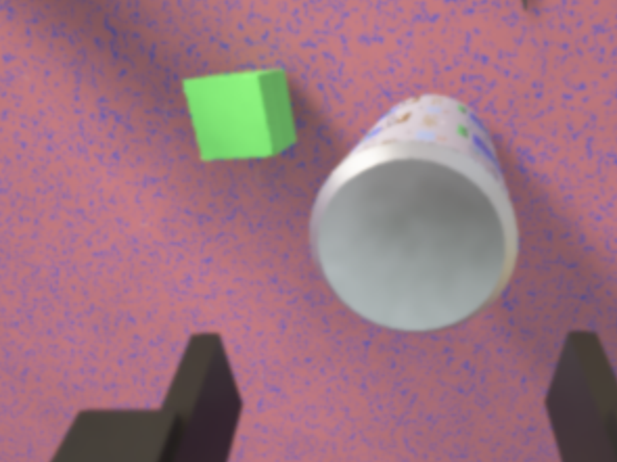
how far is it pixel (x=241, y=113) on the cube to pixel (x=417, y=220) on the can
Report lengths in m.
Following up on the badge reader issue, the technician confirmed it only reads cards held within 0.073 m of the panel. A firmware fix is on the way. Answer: About 0.124 m, straight-line.
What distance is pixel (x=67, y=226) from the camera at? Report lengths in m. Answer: Roughly 0.339 m.
